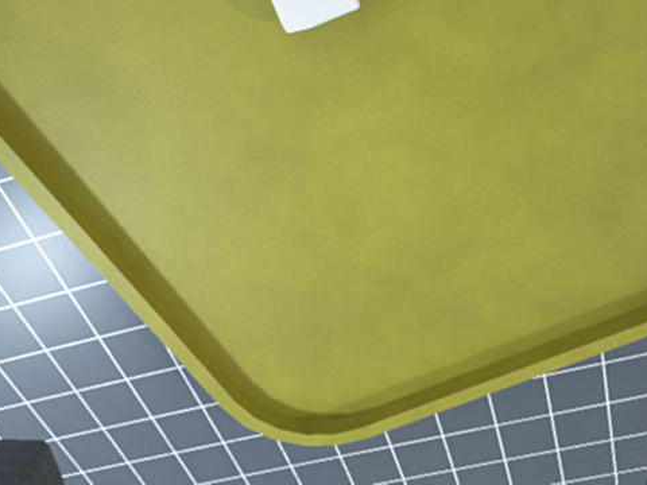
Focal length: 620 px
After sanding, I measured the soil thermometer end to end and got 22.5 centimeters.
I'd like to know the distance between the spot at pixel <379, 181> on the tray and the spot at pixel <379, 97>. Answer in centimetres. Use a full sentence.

Taking depth into account, the spot at pixel <379, 181> on the tray and the spot at pixel <379, 97> are 2.9 cm apart.

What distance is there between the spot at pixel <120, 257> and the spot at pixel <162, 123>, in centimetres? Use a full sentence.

The vector from the spot at pixel <120, 257> to the spot at pixel <162, 123> has a length of 5.4 cm.

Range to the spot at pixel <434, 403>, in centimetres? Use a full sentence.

Seen from the camera, the spot at pixel <434, 403> lies at a depth of 24.8 cm.

